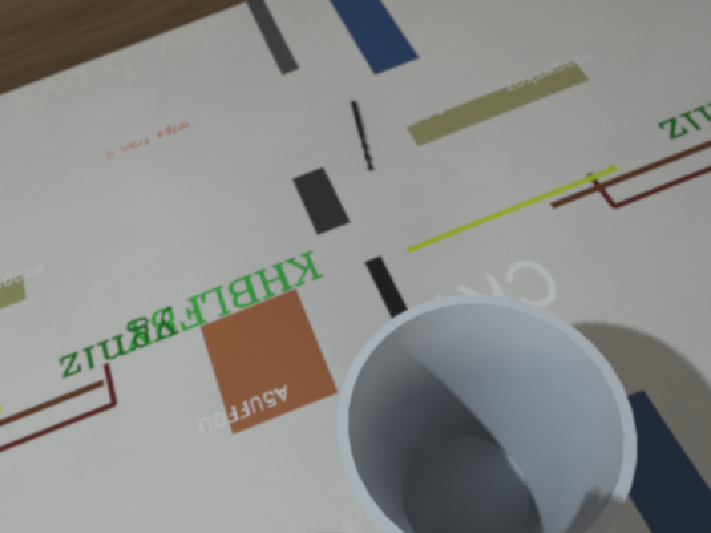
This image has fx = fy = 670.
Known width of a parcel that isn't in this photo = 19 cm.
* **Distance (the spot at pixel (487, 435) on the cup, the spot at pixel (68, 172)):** 26.8 cm.
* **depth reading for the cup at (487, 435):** 26.9 cm.
